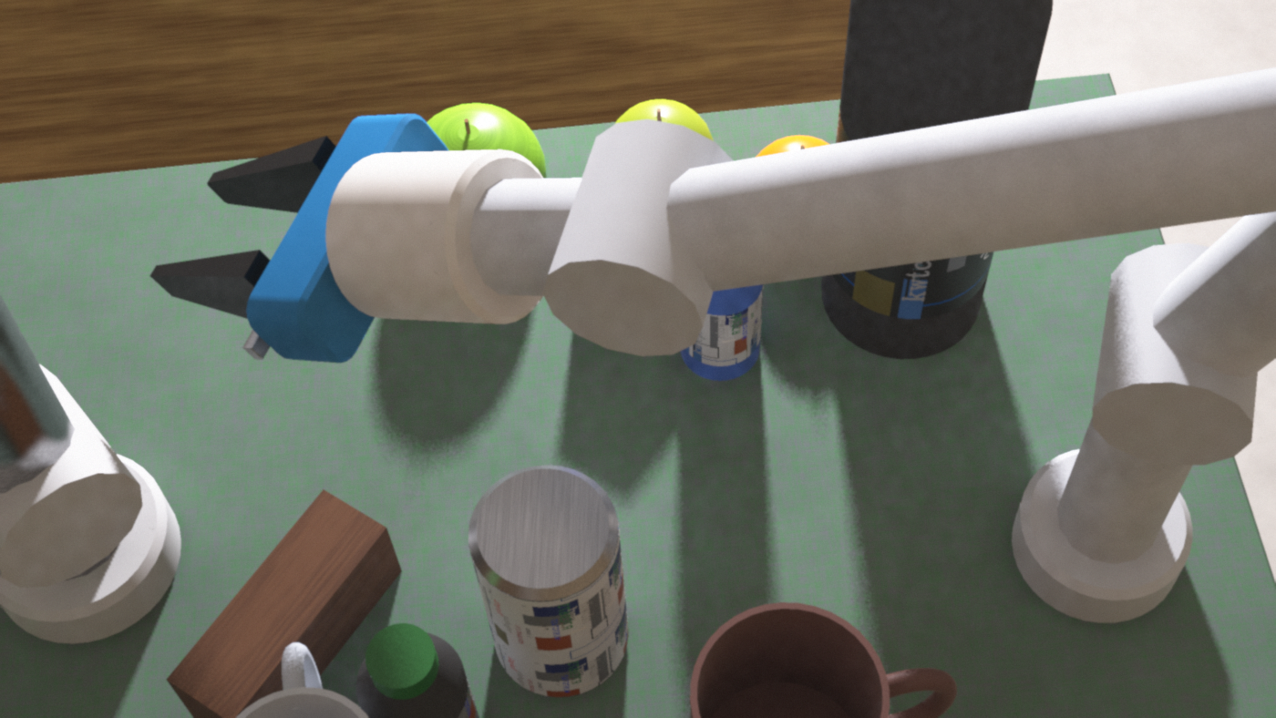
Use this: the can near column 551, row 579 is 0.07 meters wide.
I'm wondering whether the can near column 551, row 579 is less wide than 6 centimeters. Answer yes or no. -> no
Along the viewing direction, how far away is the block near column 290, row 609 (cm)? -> 89.7 centimeters
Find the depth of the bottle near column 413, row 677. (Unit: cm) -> 81.4 centimeters
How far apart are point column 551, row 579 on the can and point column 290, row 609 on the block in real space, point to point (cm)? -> 16.5 centimeters
